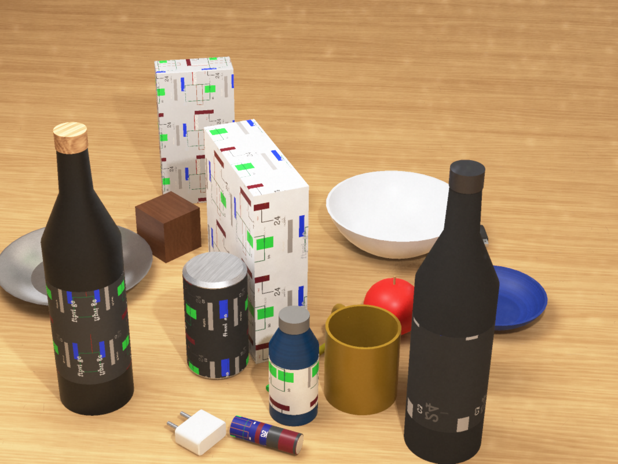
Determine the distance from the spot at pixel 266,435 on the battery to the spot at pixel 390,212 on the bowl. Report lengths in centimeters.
46.3 centimeters.
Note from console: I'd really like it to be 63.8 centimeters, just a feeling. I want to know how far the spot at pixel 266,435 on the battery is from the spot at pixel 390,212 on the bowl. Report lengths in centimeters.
46.3 centimeters.
